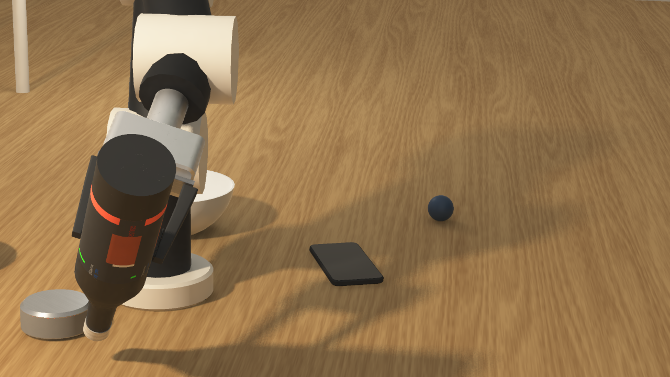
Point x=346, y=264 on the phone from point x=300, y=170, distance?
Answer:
~0.48 meters
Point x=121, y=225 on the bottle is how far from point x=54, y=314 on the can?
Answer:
~0.31 meters
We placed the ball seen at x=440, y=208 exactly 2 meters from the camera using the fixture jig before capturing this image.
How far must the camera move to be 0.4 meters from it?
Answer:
1.6 meters
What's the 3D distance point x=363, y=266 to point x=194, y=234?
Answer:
~0.28 meters
